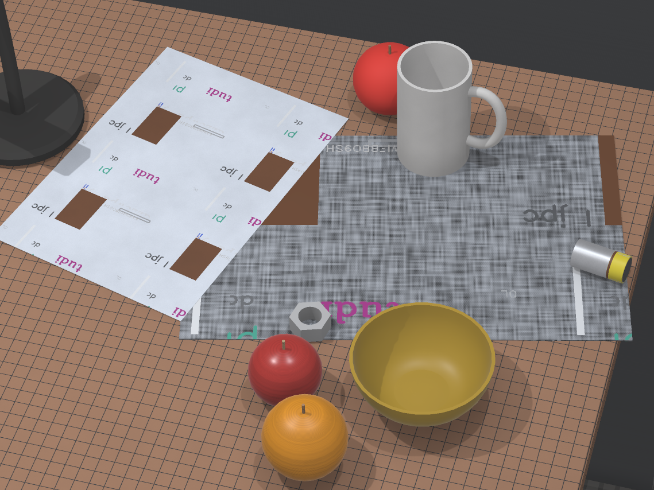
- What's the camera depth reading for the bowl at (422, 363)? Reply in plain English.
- The depth of the bowl at (422, 363) is 1.98m.
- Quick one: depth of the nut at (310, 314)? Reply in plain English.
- The nut at (310, 314) is at a depth of 2.01m.
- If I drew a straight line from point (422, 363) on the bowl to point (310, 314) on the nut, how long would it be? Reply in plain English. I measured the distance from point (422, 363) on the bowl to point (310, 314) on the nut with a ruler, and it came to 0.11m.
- Between point (422, 363) on the bowl and point (310, 314) on the nut, the distance is 0.11m.
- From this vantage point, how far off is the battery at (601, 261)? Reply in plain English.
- Seen from the camera, the battery at (601, 261) lies at a depth of 1.98m.
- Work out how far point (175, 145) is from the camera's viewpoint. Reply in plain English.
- In camera coordinates, point (175, 145) has a depth of 2.12m.
